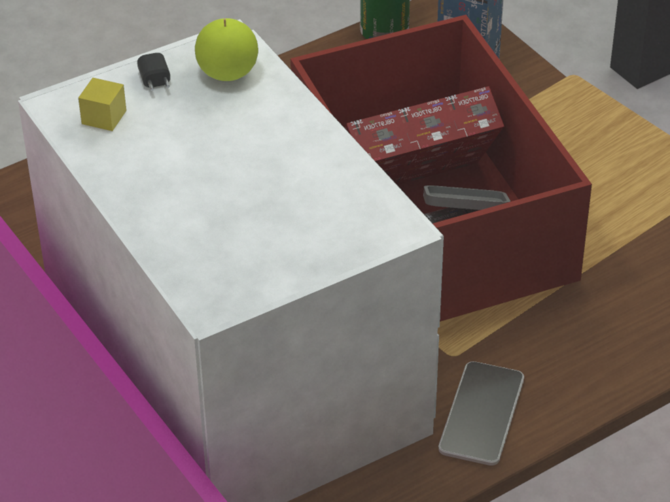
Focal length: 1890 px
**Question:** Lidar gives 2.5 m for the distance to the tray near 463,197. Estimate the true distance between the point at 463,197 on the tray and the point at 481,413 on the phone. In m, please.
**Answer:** It comes to 0.32 m.

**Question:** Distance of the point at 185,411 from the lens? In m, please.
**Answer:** 2.12 m.

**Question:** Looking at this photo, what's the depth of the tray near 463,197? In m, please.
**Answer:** No need to estimate: it's 2.5 m.

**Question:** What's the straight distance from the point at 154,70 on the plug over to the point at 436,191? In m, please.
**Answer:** 0.45 m

